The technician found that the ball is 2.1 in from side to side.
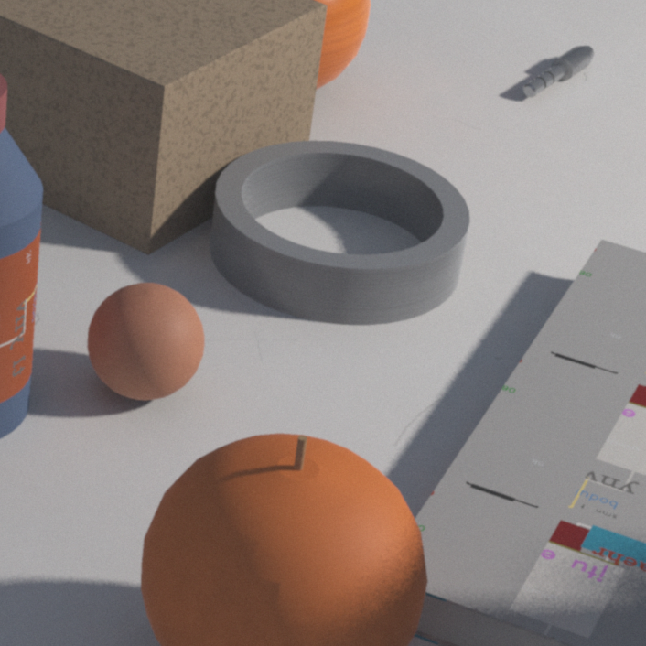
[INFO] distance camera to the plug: 53.9 in.
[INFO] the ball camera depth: 40.6 in.
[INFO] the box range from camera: 44.8 in.
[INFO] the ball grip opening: 2.1 in.
